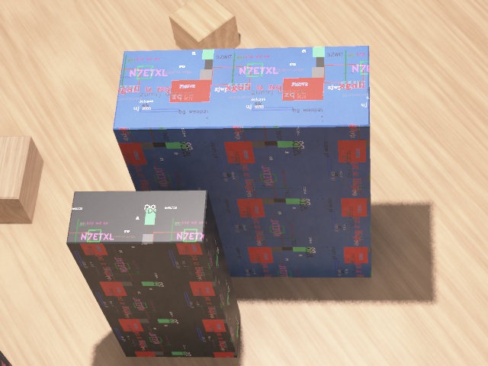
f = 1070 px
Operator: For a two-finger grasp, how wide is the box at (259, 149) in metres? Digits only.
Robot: 0.154
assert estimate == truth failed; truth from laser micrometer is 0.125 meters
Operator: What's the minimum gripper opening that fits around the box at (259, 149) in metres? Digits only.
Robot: 0.125
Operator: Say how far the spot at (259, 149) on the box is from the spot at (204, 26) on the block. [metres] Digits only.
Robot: 0.214
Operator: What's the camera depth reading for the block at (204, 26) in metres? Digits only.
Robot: 0.722
